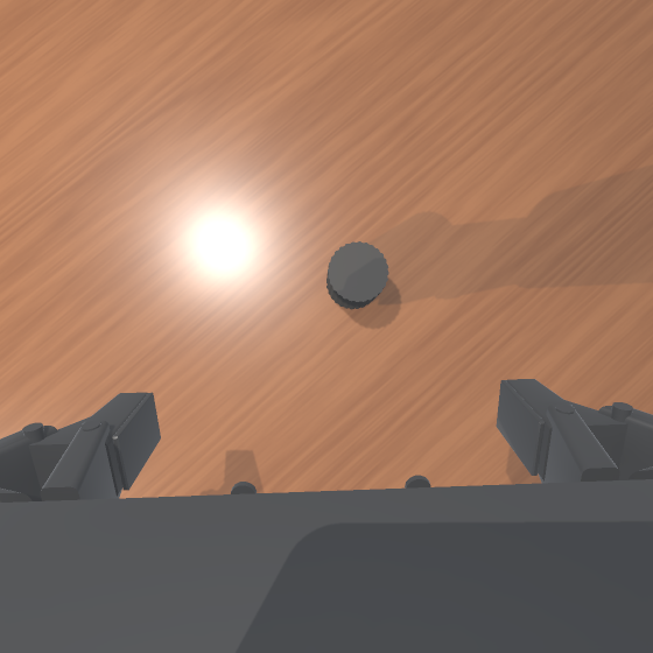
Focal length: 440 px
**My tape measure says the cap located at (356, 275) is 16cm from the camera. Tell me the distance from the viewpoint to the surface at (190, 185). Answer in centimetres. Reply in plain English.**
Depth: 18.7cm.

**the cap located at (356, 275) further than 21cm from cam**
no

